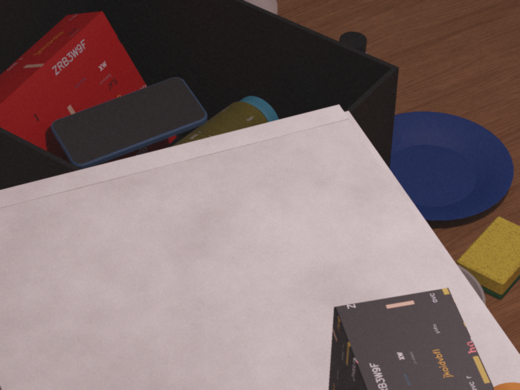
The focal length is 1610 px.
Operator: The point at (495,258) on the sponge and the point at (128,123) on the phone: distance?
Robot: About 0.4 m.
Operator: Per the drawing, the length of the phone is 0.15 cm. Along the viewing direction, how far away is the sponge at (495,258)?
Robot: About 1.64 m.
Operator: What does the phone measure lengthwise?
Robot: I think there's been a mix-up: it looks like 0.15 m, not 0.15 cm.
